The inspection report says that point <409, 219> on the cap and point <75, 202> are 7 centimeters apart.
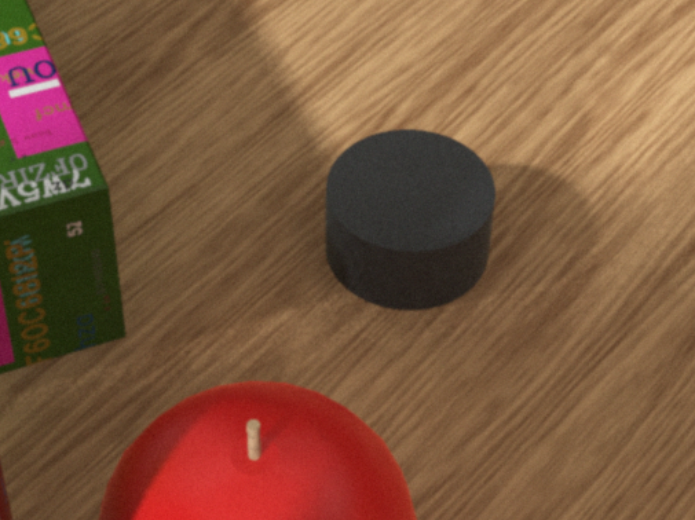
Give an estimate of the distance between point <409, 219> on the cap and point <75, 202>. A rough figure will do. 7 centimeters.
